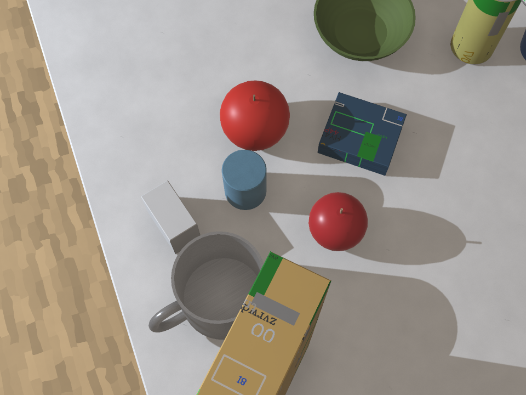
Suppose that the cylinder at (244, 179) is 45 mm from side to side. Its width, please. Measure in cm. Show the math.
Actual span ≈ 4.5 cm (from the question)
Answer: 4.5 cm
